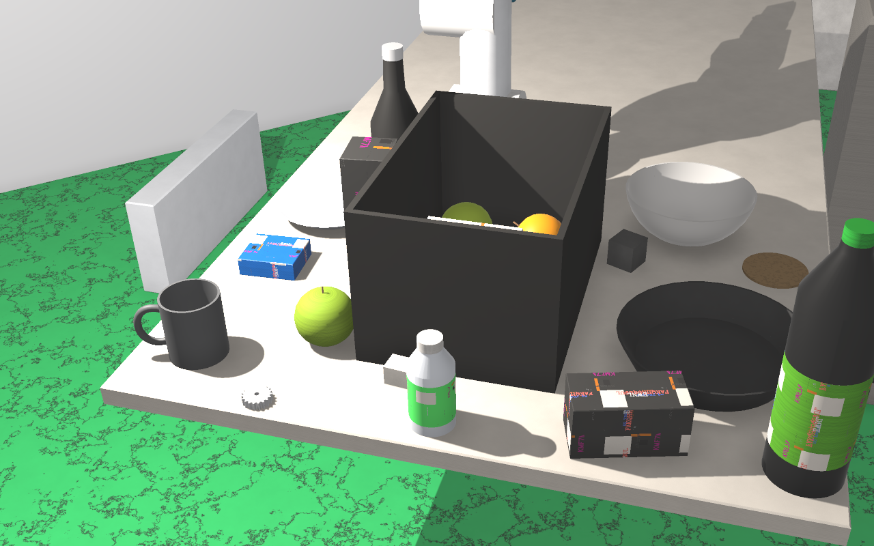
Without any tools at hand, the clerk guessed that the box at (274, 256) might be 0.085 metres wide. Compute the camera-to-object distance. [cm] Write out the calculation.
Real size ≈ 9.6 cm
Opposite edges: (241, 253), (307, 260)
Apparent size = √((307 - 241)² + (260 - 253)²) = 66 px
Focal length ≈ 980 px
Distance from the camera = focal length · real size / apparent size = 980 · 9.6 / 66 = 142.5 cm
